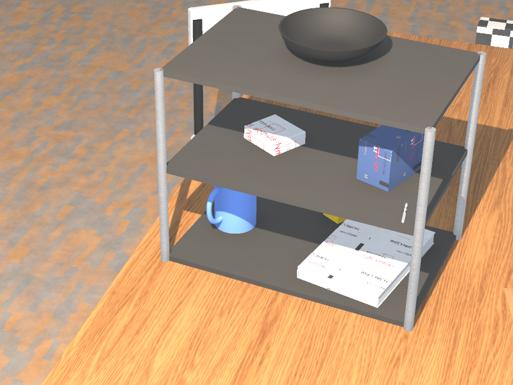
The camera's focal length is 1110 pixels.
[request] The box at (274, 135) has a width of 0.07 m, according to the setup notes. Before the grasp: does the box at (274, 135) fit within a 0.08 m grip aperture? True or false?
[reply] True.
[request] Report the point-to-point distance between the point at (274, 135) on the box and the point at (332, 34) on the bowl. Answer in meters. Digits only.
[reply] 0.16
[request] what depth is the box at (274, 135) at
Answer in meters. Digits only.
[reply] 1.5
